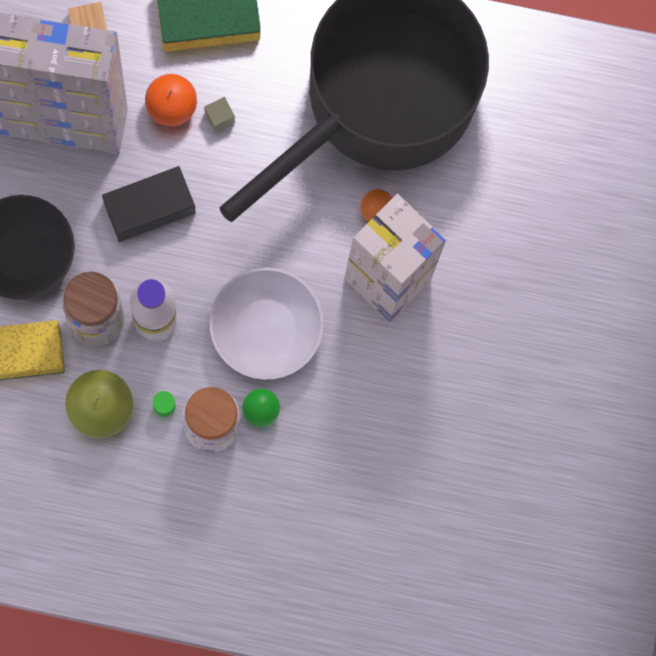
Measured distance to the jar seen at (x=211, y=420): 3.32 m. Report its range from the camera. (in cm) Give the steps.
Depth ≈ 332.0 cm (as stated)
No estimate is needed, so the answer is 332.0 cm.
